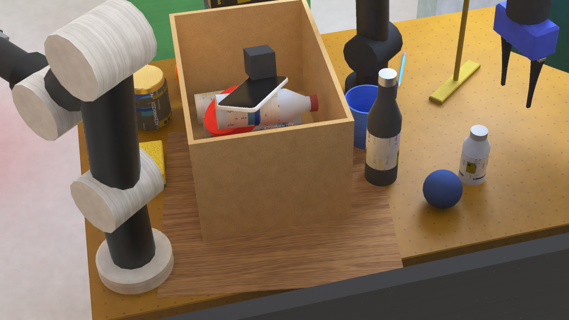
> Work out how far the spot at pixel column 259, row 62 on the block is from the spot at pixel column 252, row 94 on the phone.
about 8 centimetres
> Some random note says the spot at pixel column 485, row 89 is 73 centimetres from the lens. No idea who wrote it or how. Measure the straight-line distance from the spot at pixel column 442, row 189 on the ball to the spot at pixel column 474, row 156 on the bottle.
about 9.4 centimetres
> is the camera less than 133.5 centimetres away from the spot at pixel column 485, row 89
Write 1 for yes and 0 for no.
0
